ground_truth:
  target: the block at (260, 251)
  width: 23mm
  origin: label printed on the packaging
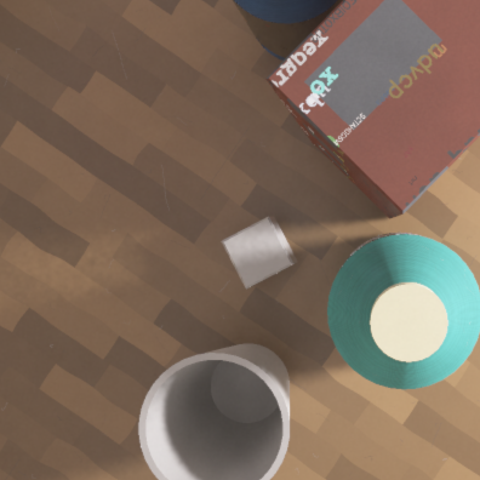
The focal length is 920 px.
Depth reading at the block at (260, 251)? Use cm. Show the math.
Physical size ≈ 2.3 cm (as stated)
Edges: (234, 264), (285, 238)
Size in pixels = √((285 - 234)² + (264 - 238)²) = 57 px
Depth = focal length × physical size / size in pixels = 920 × 2.3 / 57 = 37.1 cm
